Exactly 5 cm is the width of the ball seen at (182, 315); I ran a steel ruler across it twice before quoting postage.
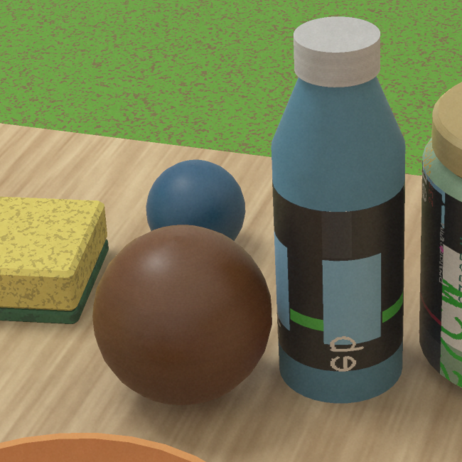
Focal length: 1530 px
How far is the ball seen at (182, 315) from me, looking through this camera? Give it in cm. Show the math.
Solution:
Real size ≈ 5.0 cm, as given
Edges: (119, 378), (246, 251)
Size in the image = √((246 - 119)² + (378 - 251)²) = 180 px
Depth = focal length × real size / size in the image = 1530 × 5.0 / 180 = 42.5 cm
